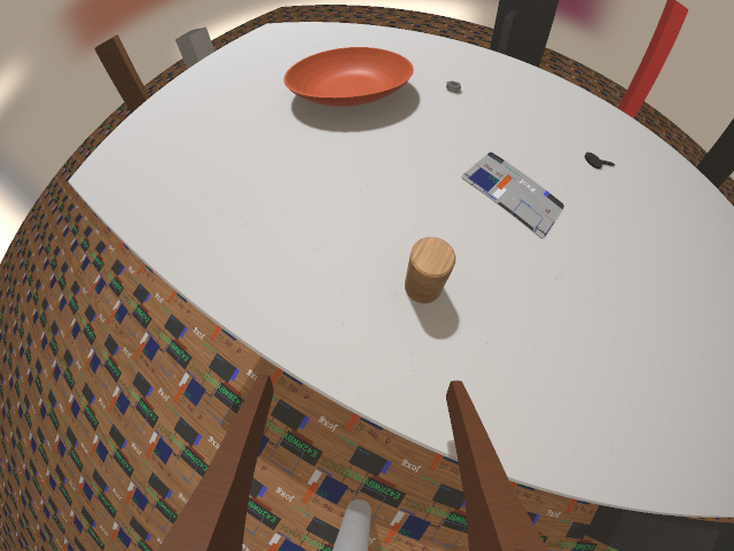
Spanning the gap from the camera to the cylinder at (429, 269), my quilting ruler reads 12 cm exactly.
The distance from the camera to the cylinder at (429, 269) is 12 cm.
